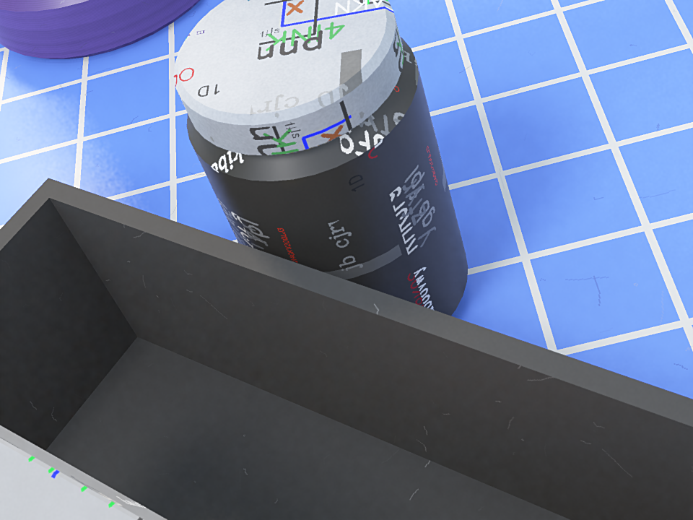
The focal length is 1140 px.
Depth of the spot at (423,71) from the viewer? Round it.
Somewhere near 0.46 metres.
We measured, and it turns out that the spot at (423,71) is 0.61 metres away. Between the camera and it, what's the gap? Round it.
The depth is 0.61 metres.
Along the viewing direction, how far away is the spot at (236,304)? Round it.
0.44 metres from the camera.
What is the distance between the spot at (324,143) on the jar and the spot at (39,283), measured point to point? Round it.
I get 0.15 metres.
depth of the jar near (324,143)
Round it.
The camera is 0.4 metres from the jar near (324,143).
